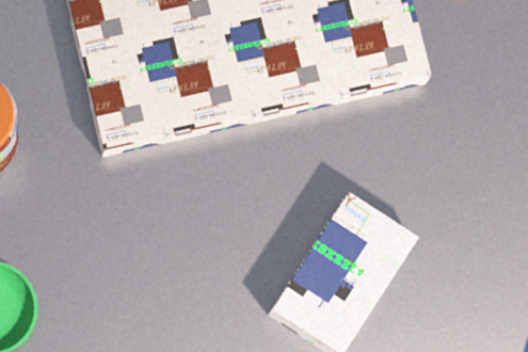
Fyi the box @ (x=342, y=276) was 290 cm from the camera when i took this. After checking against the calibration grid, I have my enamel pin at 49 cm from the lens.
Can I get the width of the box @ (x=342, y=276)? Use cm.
approximately 8 cm
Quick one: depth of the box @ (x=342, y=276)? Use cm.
290 cm
